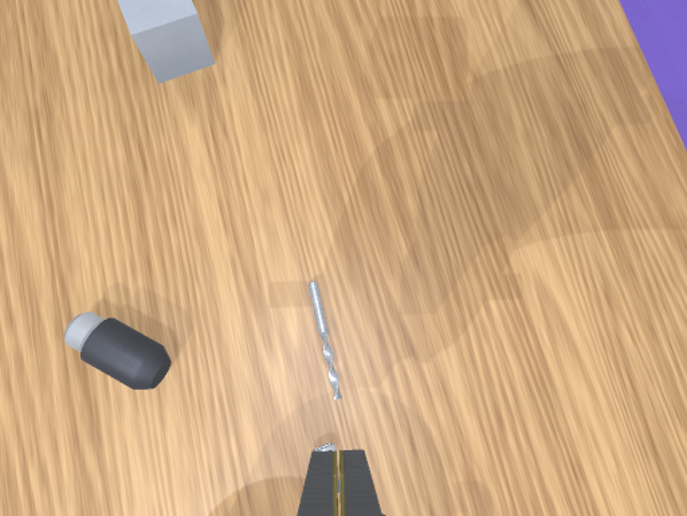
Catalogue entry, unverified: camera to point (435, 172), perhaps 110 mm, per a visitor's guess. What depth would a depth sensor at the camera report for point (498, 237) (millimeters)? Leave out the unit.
267
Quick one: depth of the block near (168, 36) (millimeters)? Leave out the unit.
249
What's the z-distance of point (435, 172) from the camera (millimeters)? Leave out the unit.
274
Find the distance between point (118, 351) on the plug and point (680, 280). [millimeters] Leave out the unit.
296
